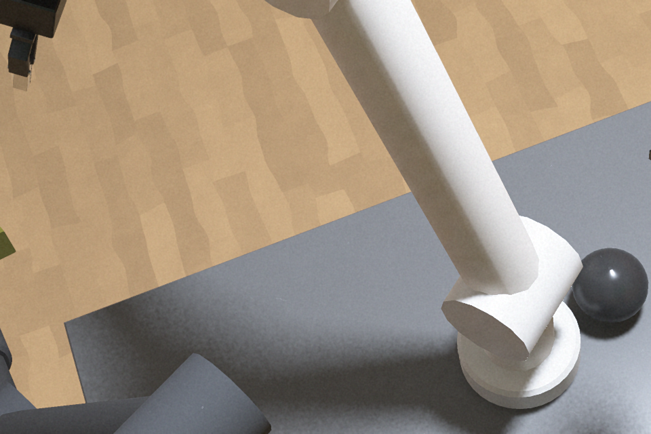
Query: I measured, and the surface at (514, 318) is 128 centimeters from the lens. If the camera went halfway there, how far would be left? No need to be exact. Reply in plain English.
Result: Going by the figure you gave, it's 64 centimeters.
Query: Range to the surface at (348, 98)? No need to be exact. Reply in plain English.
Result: That's 278 centimeters.
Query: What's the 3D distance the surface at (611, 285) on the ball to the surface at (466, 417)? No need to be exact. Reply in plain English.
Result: It comes to 18 centimeters.
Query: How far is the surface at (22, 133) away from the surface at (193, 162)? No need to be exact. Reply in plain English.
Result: It comes to 35 centimeters.
